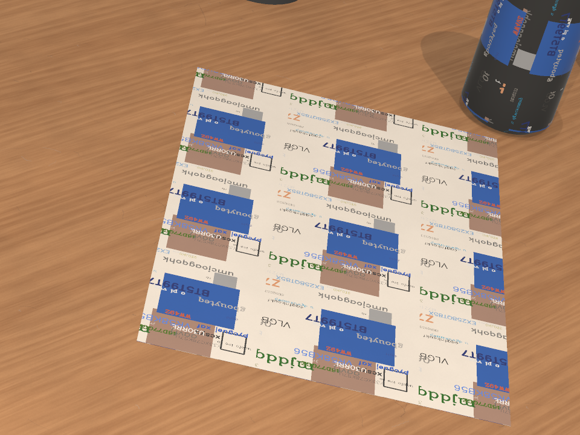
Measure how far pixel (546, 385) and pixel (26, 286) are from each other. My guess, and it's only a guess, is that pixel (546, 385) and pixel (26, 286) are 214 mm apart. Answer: Approximately 298 mm.
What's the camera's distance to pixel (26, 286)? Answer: The depth is 987 mm.
